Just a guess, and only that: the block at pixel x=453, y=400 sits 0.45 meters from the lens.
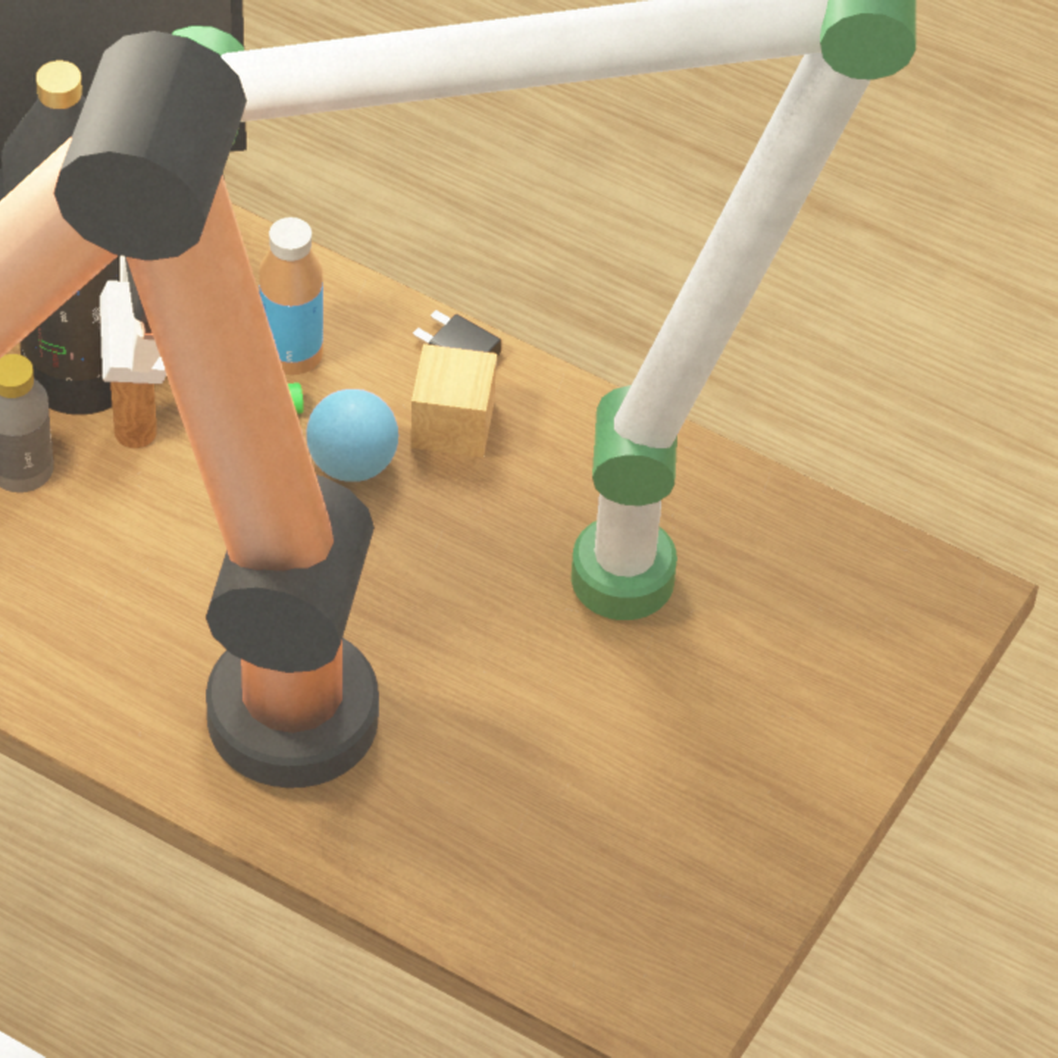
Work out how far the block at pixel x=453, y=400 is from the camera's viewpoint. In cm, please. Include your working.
Physical span ~ 5.7 cm
Opposite edges: (414, 395), (492, 406)
Span in the image = sqrt((492 - 414)**2 + (406 - 395)**2) = 79 px
Focal length ~ 3960 px
Distance from the camera = focal length * physical span / span in the image = 3960 * 5.7 / 79 = 285.7 cm
